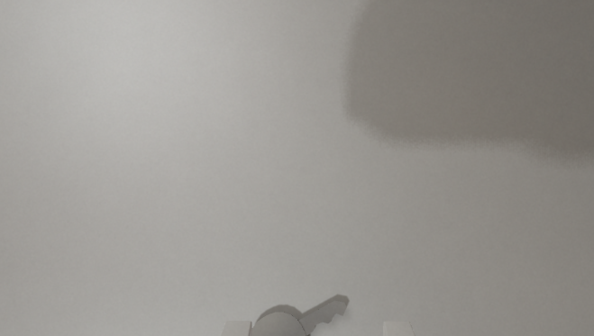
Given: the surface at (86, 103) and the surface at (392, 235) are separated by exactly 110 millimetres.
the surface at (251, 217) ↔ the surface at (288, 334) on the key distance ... 37 millimetres.
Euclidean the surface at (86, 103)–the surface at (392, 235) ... 110 millimetres.
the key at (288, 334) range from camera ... 171 millimetres.
